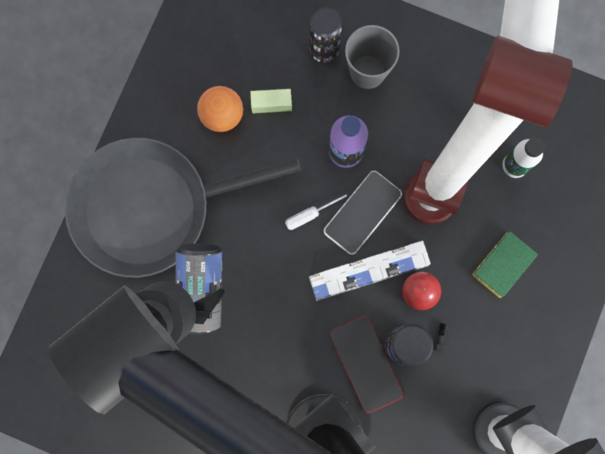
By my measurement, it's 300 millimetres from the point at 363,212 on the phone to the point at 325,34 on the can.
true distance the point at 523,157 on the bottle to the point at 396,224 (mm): 237
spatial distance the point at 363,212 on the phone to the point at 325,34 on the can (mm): 300
